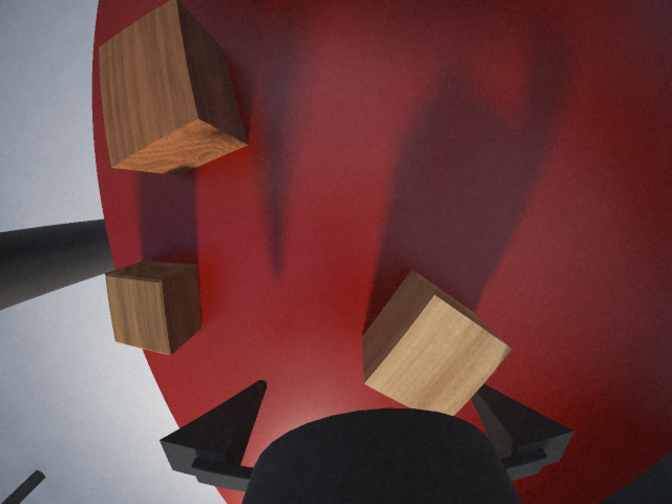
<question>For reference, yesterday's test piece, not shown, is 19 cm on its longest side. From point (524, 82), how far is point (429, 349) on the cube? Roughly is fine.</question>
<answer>approximately 16 cm</answer>
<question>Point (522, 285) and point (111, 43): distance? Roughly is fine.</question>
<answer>approximately 26 cm</answer>
